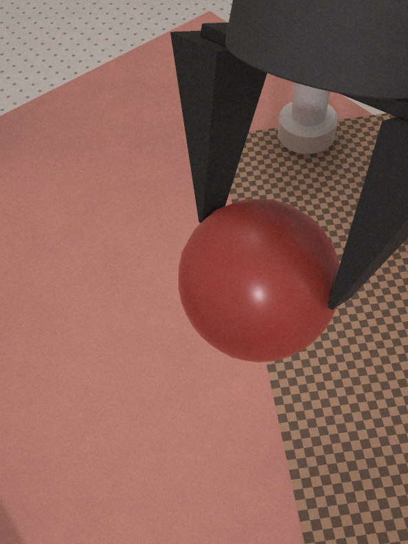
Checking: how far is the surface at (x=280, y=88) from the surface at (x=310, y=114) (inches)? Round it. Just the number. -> 5
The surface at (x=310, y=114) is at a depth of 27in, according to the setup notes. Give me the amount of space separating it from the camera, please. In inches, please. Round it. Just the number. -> 27
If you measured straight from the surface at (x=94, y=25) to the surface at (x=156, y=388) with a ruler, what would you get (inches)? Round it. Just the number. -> 74
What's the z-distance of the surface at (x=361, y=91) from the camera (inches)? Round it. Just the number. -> 8
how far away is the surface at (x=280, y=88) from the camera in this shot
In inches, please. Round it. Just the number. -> 32
